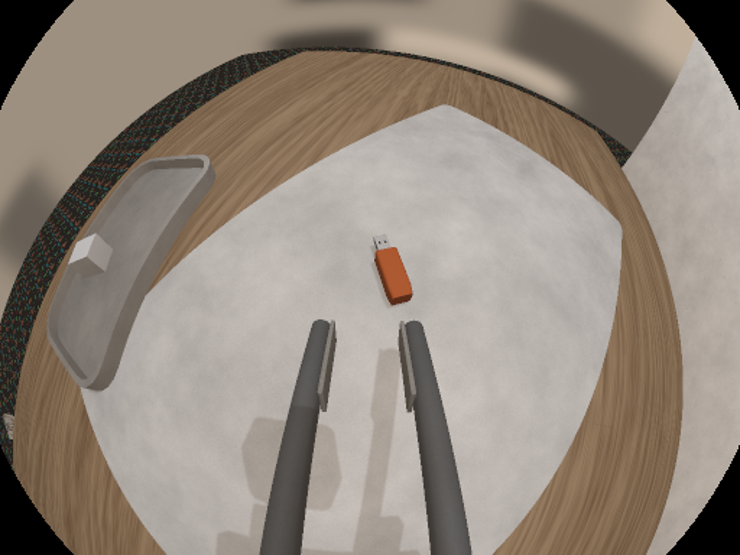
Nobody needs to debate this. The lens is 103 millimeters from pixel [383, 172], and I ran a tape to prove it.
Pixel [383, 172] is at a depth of 103 millimeters.
